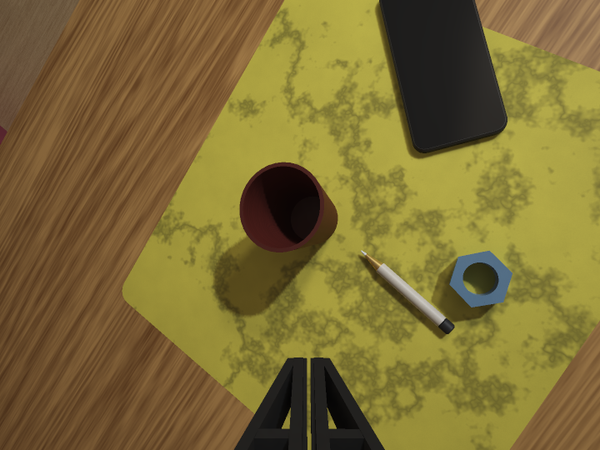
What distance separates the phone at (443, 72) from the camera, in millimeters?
343 millimetres.
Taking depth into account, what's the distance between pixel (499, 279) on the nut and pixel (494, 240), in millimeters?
36 millimetres.
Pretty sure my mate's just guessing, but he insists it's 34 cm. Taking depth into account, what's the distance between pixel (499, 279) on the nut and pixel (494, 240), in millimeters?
36 millimetres.
